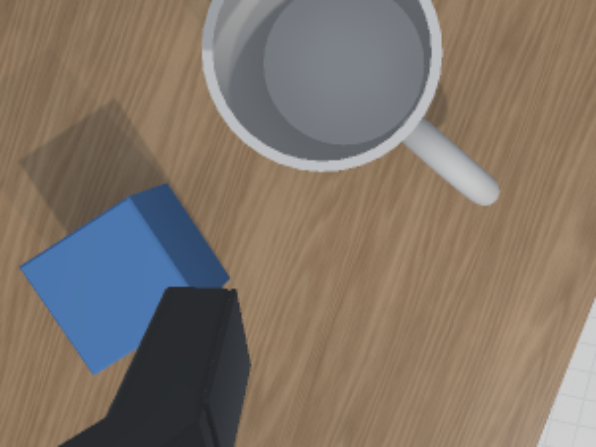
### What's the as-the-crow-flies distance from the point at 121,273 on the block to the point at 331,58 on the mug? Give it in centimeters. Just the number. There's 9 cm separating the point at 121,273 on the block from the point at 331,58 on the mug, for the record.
9

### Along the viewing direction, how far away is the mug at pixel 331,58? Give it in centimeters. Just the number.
24.5

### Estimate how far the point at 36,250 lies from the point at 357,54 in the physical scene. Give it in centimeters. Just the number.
12.3

